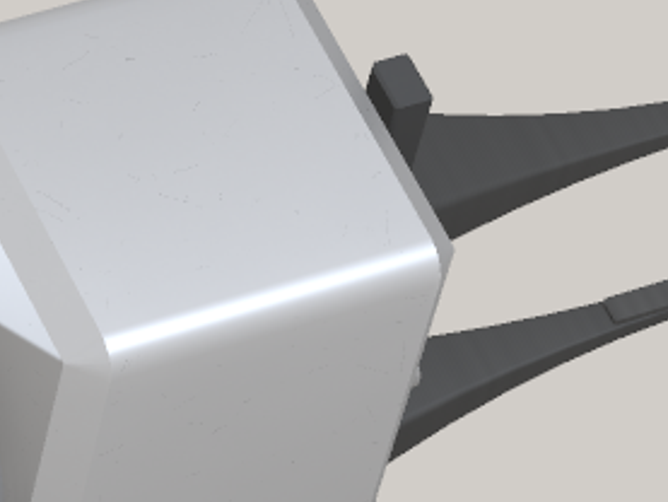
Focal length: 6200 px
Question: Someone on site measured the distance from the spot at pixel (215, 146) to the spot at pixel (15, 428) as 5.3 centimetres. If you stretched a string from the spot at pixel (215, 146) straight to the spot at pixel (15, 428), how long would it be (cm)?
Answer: 5.3 centimetres.

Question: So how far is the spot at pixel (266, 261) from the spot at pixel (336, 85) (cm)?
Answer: ~3.7 centimetres.

